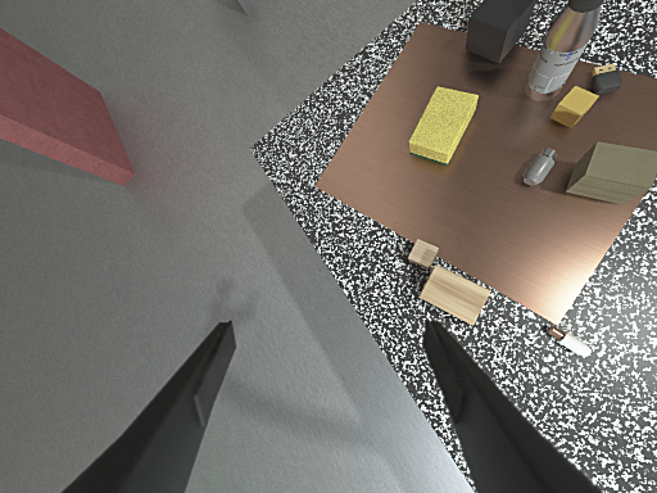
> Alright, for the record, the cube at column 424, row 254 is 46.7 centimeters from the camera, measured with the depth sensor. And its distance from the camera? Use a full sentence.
The distance between the lens and the cube at column 424, row 254 is 46.7 centimeters.
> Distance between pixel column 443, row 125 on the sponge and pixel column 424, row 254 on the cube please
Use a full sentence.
From pixel column 443, row 125 on the sponge to pixel column 424, row 254 on the cube it is 22 centimeters.
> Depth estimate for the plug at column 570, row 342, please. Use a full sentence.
The z-distance from the camera to the plug at column 570, row 342 is 39.8 centimeters.
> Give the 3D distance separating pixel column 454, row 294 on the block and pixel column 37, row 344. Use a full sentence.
Measured in 3D, the distance from pixel column 454, row 294 on the block to pixel column 37, row 344 is 264.2 centimeters.
